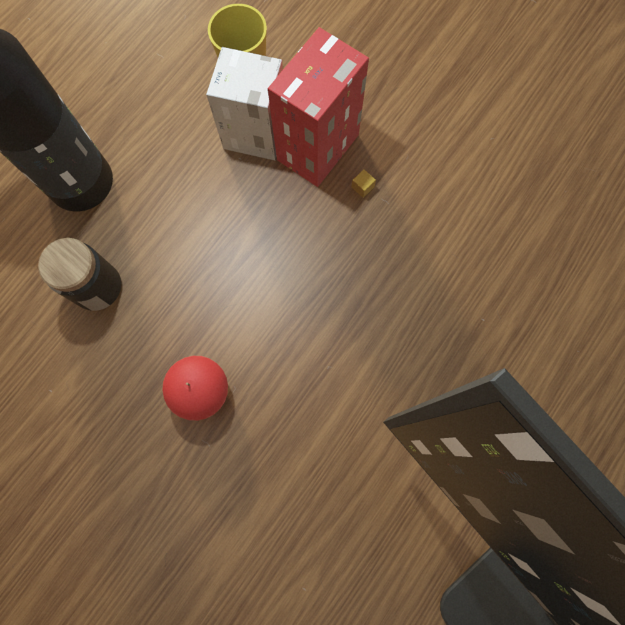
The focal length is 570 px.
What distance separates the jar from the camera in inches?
The depth is 24.5 inches.
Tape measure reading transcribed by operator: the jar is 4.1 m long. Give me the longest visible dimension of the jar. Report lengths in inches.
Roughly 4.1 inches. The 4.1 m figure must have the wrong number or unit.
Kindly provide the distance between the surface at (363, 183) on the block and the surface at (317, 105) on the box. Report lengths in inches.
Just about 5.9 inches.
